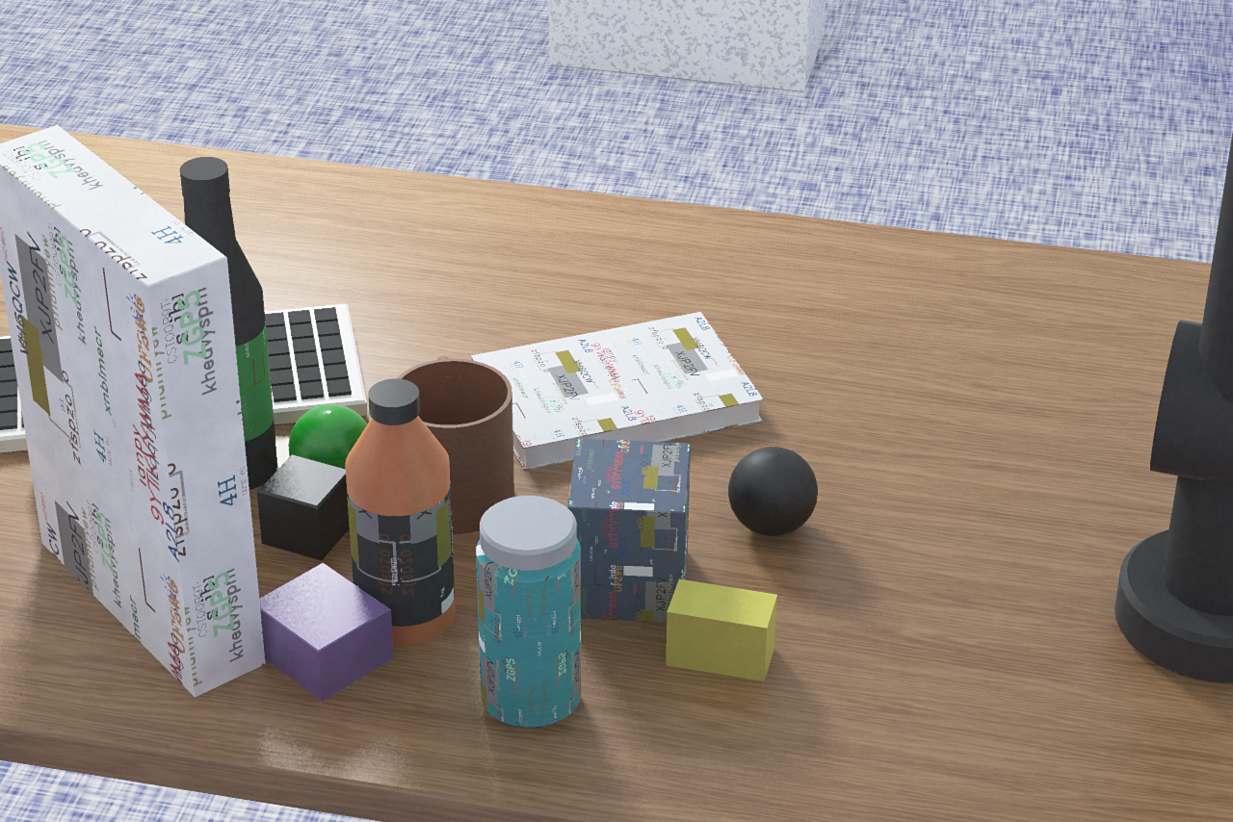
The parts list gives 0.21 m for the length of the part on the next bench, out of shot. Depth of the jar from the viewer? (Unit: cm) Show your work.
Real span ≈ 14.1 cm
Edge pixels: (528, 496), (528, 727)
Span in pixels = 727 - 496 = 231 px
Focal length ≈ 2540 px
Depth = focal length × real span / span in pixels = 2540 × 14.1 / 231 = 155.0 cm
